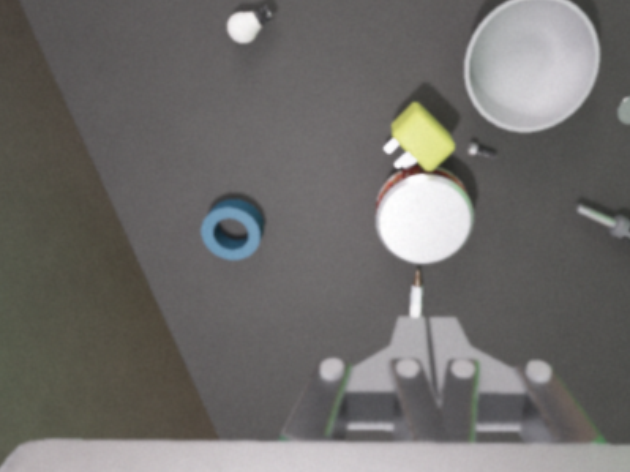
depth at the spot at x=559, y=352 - 51.4 cm
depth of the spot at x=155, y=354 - 94.9 cm
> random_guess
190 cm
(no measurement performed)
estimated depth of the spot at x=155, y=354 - 94.9 cm
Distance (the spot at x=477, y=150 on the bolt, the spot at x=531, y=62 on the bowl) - 8.5 cm
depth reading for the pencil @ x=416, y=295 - 49 cm
